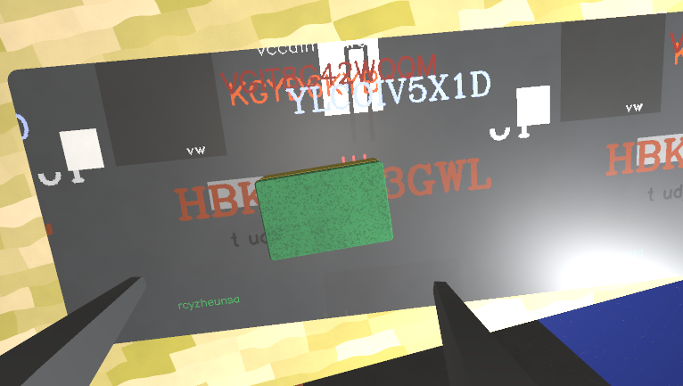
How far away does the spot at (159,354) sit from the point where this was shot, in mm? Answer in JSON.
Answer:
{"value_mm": 325}
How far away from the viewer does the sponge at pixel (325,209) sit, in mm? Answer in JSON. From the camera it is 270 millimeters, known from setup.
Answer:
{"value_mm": 270}
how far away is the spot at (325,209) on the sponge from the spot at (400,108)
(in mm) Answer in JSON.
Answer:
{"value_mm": 107}
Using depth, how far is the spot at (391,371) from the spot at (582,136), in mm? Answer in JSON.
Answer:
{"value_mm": 706}
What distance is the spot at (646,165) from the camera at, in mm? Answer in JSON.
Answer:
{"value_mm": 311}
